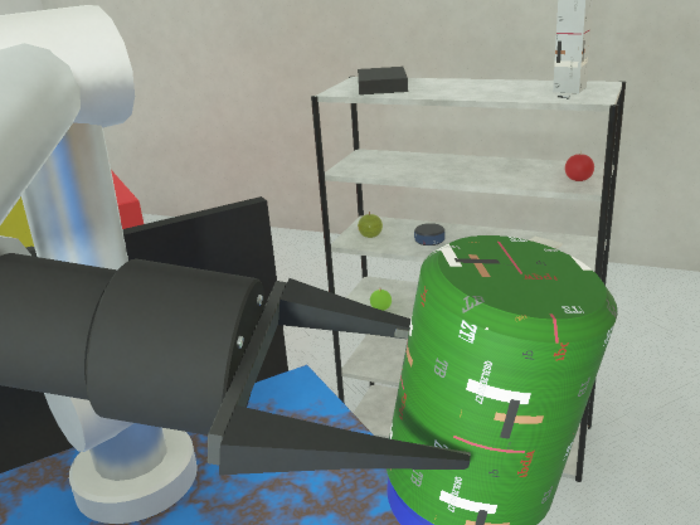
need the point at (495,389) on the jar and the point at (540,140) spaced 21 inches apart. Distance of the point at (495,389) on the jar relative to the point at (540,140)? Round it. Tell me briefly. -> ~119 inches
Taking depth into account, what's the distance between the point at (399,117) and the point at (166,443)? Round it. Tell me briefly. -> Just about 108 inches.
